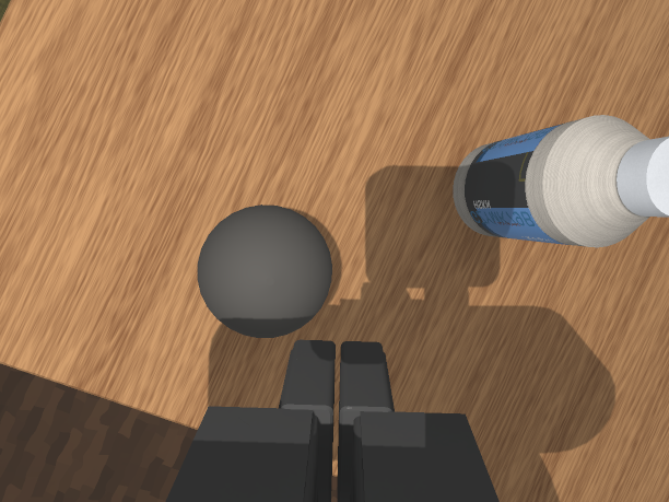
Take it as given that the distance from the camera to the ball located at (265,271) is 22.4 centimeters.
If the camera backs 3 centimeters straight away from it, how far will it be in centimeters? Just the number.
25.4
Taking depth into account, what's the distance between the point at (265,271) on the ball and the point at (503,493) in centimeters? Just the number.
28.6
